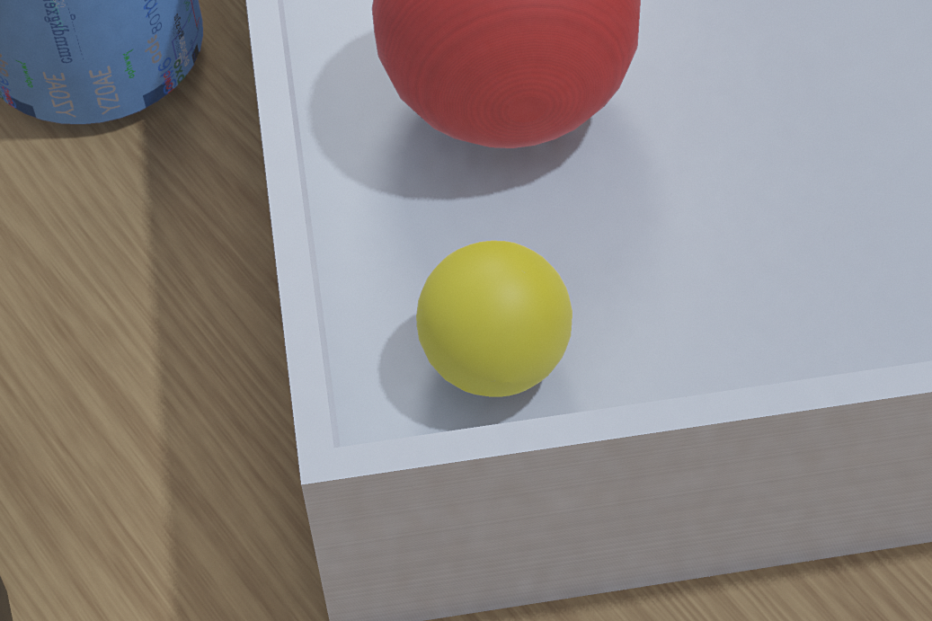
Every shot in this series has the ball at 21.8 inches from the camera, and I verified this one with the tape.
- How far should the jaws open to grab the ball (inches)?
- 1.8 inches
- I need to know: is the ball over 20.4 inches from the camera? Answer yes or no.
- yes
